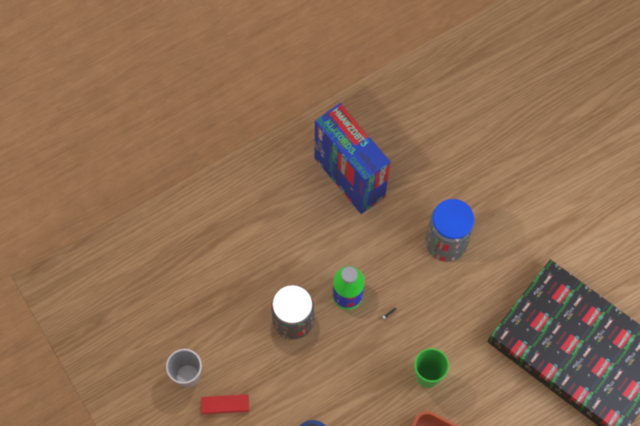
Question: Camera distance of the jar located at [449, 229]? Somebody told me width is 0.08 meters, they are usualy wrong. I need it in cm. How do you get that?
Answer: Actual span ≈ 8.3 cm
Endpoints: (429, 223), (470, 237)
Span in the image = √((470 - 429)² + (237 - 223)²) = 43 px
Focal length ≈ 1320 px
Depth = focal length × actual span / span in the image = 1320 × 8.3 / 43 = 254.8 cm
